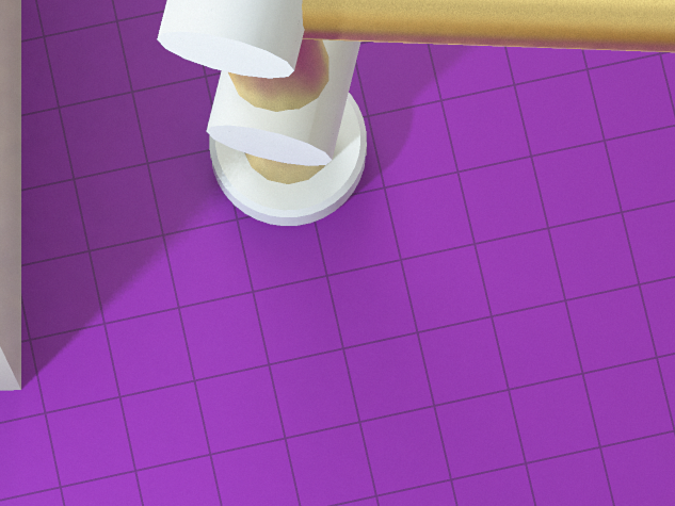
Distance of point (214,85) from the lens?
The camera is 253 cm from point (214,85).
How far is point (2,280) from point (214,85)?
About 25 cm apart.
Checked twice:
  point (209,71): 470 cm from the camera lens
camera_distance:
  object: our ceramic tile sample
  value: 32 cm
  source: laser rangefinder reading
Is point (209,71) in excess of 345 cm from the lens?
yes
